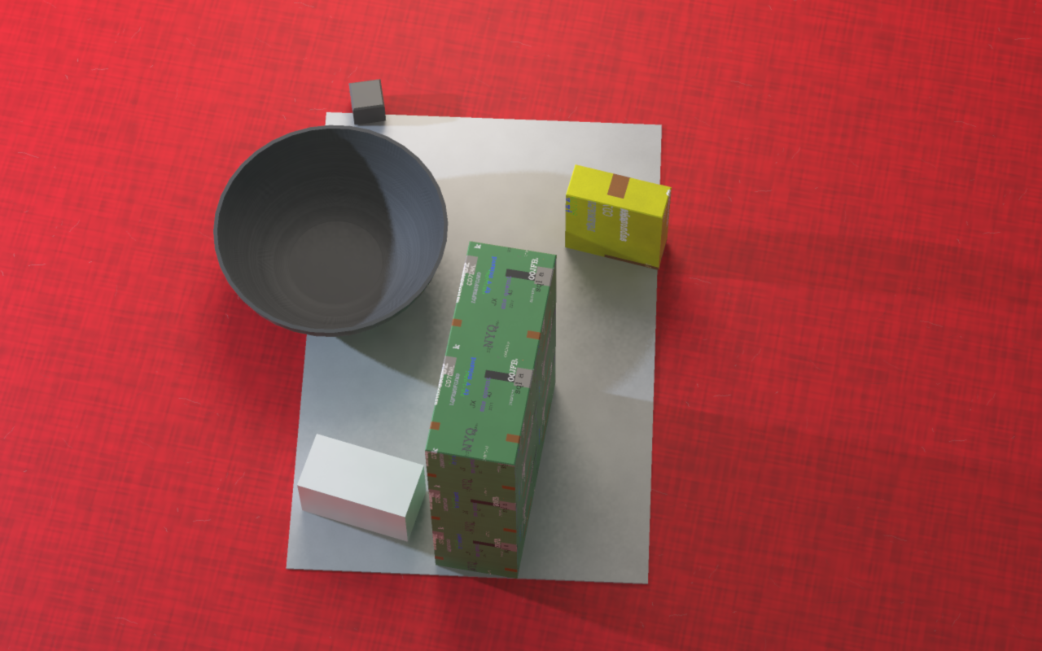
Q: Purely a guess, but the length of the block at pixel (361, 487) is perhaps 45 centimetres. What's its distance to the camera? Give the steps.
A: Real size ≈ 8.9 cm
Edge pixels: (303, 470), (420, 504)
Size in pixels = sqrt((420 - 303)^2 + (504 - 470)^2) = 122 px
Focal length ≈ 2870 px
Distance = focal length * real size / size in pixels = 2870 * 8.9 / 122 = 209.4 cm
